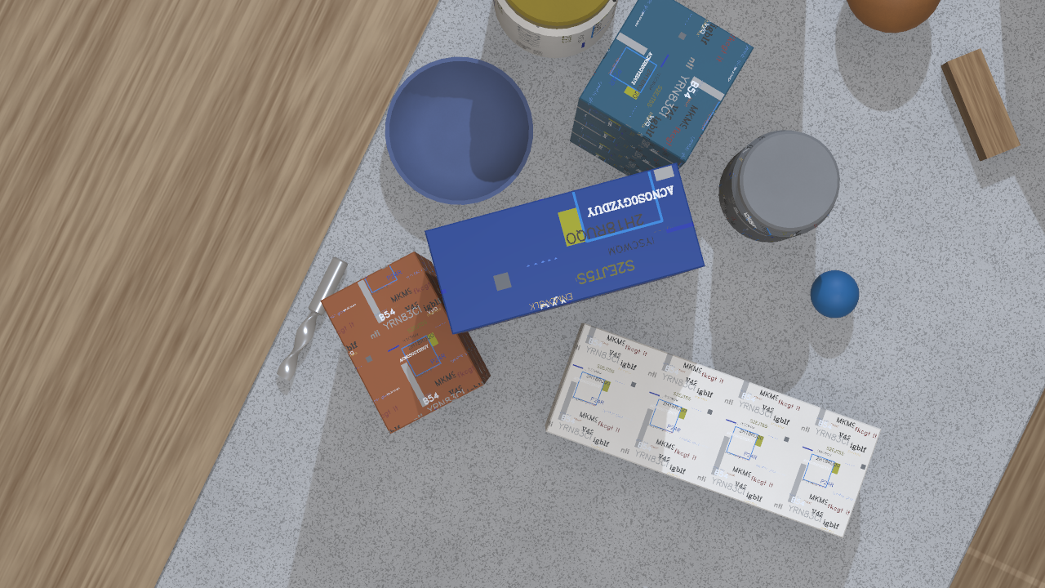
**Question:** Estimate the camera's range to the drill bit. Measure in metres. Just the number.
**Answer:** 1.094

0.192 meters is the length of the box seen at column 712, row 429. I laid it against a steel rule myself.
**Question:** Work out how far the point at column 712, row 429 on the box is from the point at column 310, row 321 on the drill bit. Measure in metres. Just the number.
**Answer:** 0.265

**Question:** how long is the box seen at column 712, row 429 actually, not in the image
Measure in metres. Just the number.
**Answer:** 0.192

